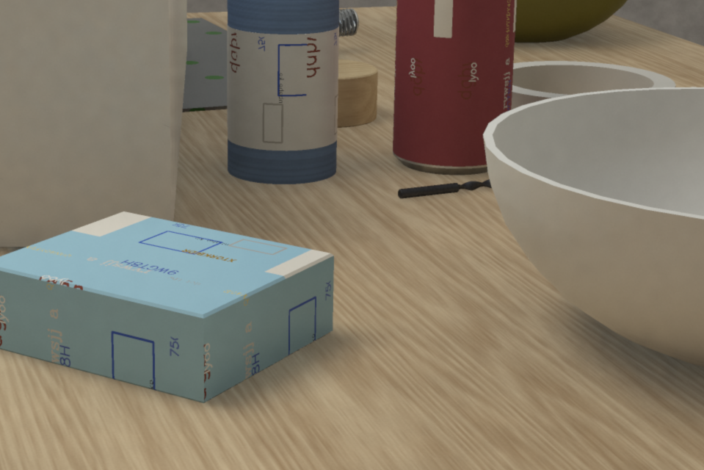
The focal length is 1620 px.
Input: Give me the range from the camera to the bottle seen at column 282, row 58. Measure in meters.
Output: 0.681
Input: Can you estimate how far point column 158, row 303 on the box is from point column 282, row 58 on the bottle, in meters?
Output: 0.235
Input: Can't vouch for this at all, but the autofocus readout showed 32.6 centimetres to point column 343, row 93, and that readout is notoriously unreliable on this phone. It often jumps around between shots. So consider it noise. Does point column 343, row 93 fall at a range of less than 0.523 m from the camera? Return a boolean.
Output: False
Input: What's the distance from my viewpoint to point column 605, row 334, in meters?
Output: 0.528
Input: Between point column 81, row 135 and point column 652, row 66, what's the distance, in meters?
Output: 0.478
